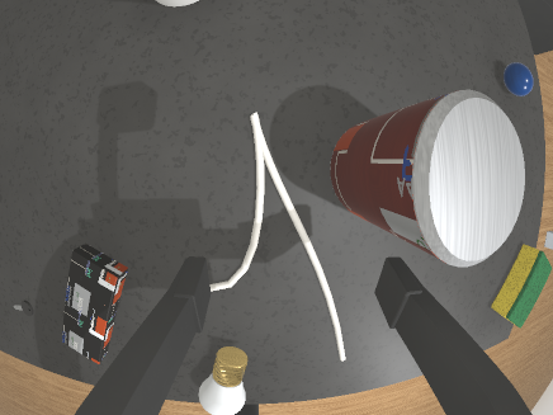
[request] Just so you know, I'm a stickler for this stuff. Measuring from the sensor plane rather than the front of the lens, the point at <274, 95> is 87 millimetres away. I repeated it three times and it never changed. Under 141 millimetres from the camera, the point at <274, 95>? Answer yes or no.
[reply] Yes.
